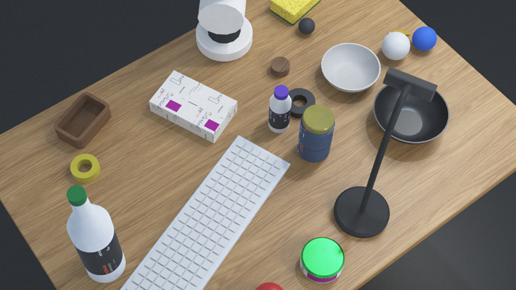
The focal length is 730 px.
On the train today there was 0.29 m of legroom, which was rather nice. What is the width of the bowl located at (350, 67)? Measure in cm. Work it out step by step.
Distance from the camera ≈ 165.2 cm
Edges: (321, 61), (380, 73)
Apparent size = √((380 − 321)² + (73 − 61)²) = 60 px
True size = distance from the camera × apparent size / focal length = 165.2 × 60 / 730 = 13.6 cm
